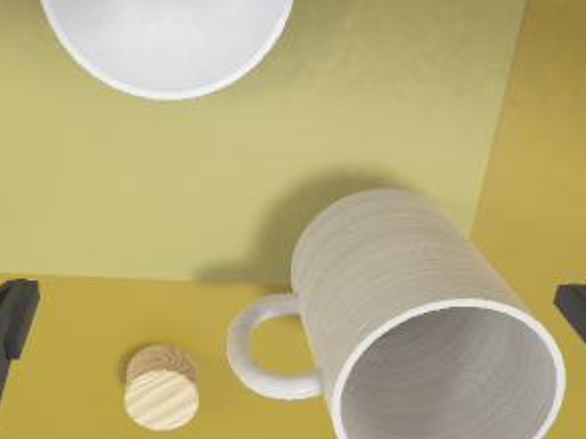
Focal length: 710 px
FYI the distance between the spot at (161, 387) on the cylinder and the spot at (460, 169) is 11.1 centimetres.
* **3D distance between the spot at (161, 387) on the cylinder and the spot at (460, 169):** 11.1 centimetres
